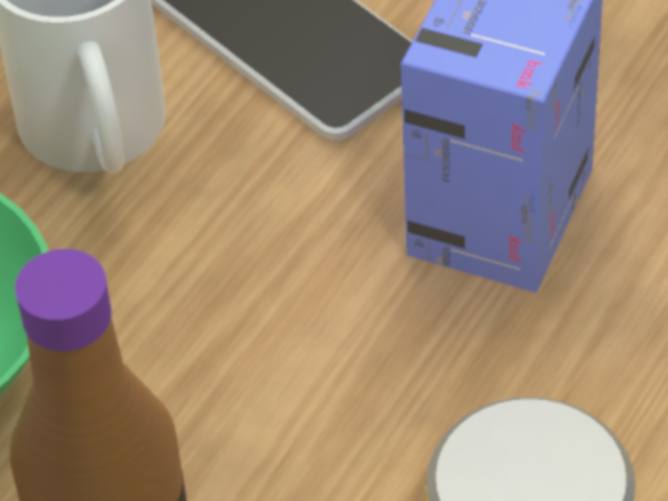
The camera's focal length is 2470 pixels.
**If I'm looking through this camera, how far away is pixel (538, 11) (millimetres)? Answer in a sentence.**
Pixel (538, 11) is at a depth of 1037mm.

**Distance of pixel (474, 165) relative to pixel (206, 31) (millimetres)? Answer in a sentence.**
As the crow flies, pixel (206, 31) to pixel (474, 165) is 206mm.

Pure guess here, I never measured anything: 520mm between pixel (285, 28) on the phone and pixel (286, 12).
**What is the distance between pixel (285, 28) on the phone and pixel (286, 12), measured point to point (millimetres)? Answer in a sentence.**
Pixel (285, 28) on the phone and pixel (286, 12) are 11mm apart.

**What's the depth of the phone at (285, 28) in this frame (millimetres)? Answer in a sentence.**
Along the camera's viewing axis, the phone at (285, 28) is 1202mm out.

